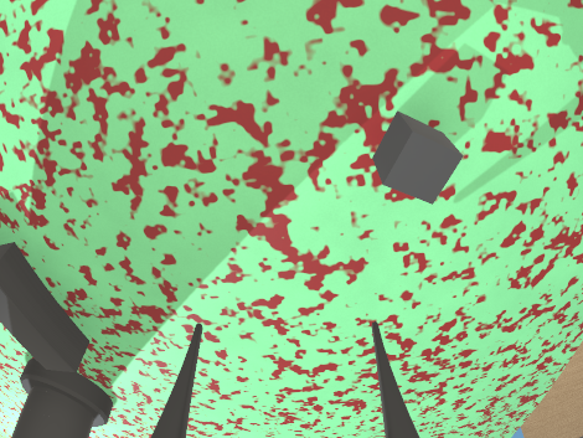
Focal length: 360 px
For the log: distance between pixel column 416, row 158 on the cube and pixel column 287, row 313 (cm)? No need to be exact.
It comes to 11 cm.
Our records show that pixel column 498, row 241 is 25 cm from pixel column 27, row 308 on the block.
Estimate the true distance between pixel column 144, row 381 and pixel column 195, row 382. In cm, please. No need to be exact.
Straight line: 4 cm.
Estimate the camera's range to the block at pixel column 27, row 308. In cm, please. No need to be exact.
That's 16 cm.
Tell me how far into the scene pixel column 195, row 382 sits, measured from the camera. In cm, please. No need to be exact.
23 cm from the camera.
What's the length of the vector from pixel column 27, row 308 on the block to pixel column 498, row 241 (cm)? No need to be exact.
You said it's 25 cm.
